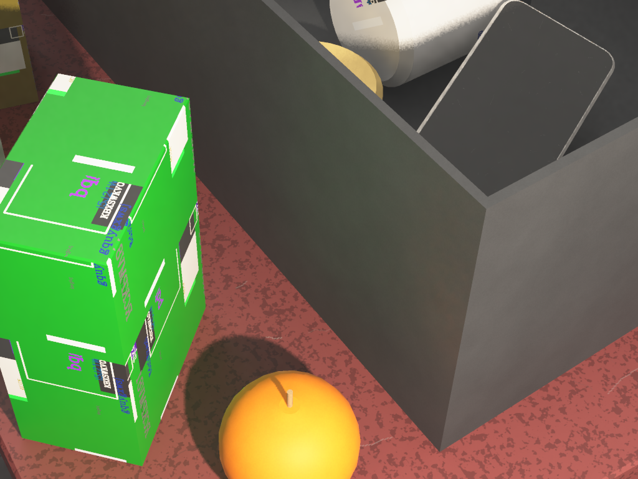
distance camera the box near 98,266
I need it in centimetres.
44
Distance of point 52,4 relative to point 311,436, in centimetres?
39.8
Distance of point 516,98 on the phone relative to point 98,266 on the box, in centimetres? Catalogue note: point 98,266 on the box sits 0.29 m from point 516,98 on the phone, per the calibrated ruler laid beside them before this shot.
29
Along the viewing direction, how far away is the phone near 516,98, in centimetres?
61.7
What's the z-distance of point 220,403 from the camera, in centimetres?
52.9
